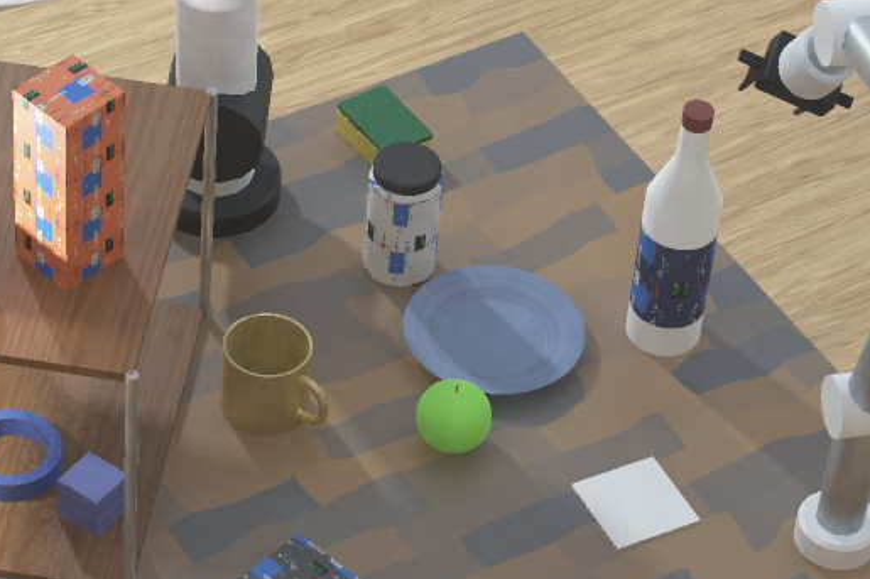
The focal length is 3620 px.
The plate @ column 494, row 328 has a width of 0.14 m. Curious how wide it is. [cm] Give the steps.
Real size ≈ 14.0 cm (your figure)
So the width is 14.0 cm.
